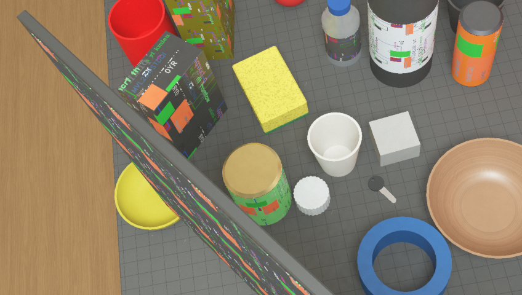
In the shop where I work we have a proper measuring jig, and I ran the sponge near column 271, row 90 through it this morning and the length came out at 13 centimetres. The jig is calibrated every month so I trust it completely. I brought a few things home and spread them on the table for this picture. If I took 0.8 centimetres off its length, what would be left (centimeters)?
12.2 centimetres

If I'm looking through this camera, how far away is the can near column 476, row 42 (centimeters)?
~102.3 centimetres

